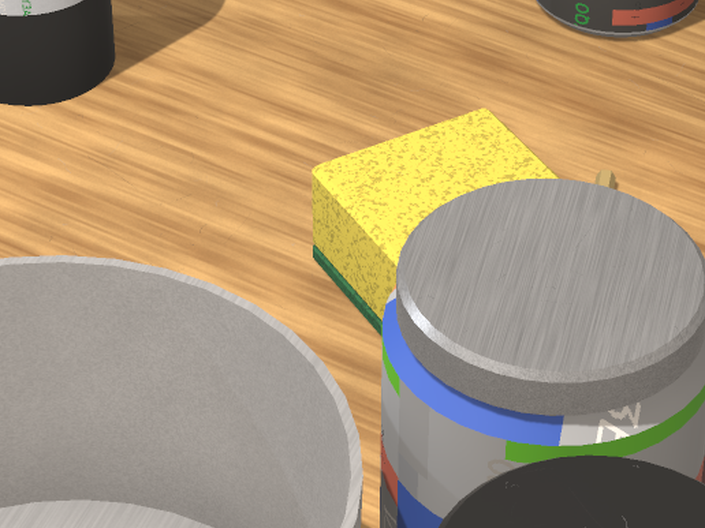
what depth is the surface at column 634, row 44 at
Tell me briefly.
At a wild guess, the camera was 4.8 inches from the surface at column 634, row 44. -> About 36.6 inches from the camera.
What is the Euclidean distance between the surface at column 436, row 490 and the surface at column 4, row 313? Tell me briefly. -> About 5.5 inches, straight-line.
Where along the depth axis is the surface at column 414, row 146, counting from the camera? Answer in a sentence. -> It's roughly 32.1 inches from the lens.
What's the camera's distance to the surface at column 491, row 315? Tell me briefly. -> 24.2 inches or so.
